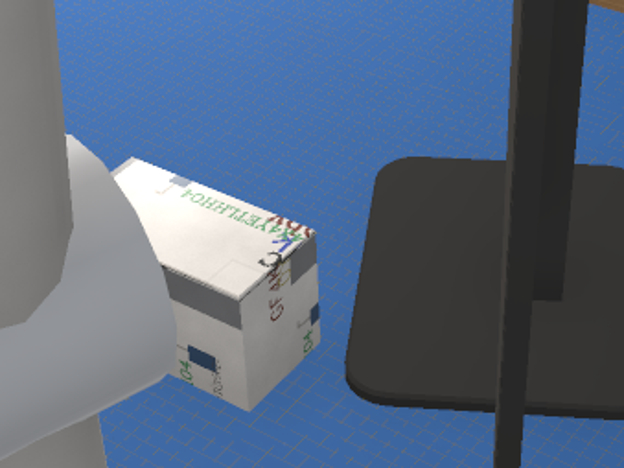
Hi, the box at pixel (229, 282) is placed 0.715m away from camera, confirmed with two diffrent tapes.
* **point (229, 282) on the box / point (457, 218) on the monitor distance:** 0.199m
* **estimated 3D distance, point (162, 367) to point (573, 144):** 0.302m
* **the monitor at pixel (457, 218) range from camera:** 0.864m
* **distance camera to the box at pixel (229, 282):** 0.715m
